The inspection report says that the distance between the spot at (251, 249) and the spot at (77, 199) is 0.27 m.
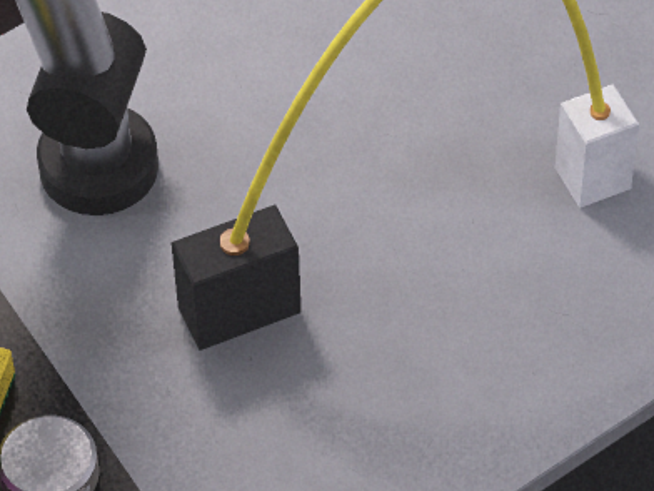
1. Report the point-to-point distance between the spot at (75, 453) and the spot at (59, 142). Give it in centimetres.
~42 cm.
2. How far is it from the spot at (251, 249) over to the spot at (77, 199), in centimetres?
27 cm.
